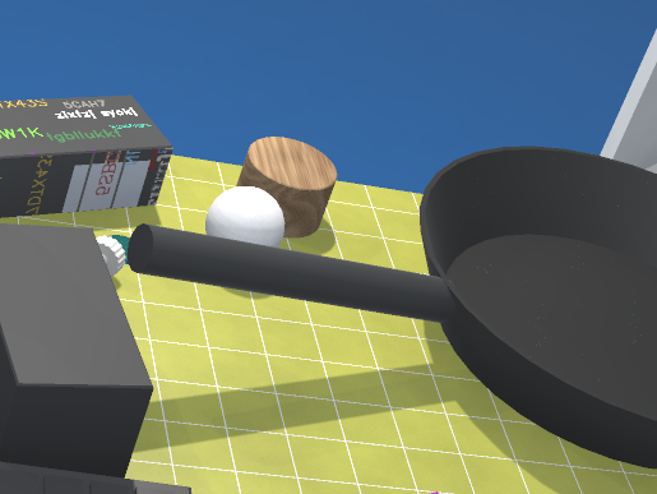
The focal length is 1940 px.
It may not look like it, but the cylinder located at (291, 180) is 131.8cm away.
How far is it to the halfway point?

65.9cm

